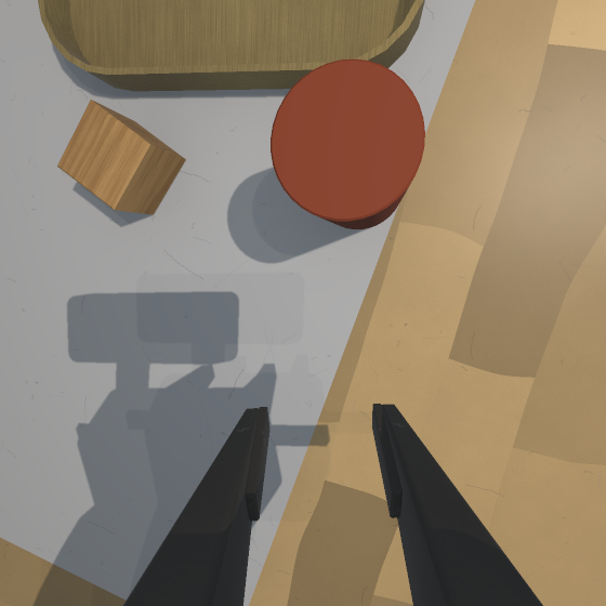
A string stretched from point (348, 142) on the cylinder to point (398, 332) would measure 0.104 metres.
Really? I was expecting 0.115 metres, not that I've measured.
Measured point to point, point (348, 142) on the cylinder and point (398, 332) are 0.104 metres apart.
